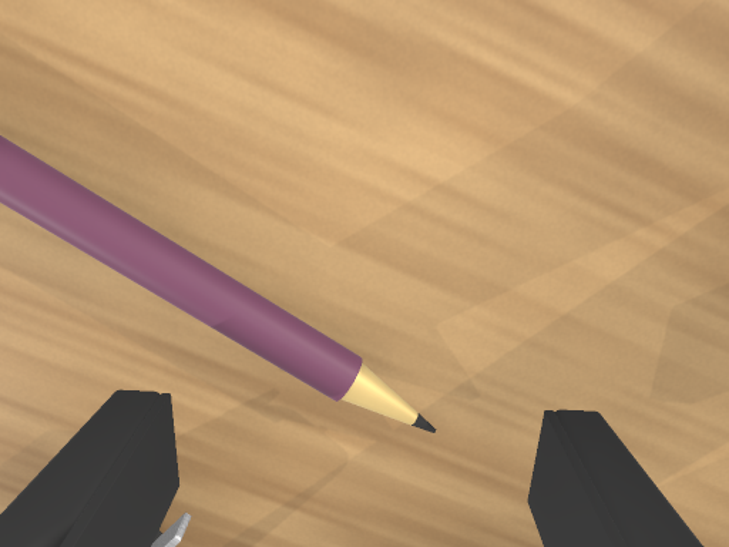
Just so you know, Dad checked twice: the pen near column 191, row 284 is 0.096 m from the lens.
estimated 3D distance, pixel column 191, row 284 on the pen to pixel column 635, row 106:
0.083 m
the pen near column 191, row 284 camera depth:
0.096 m
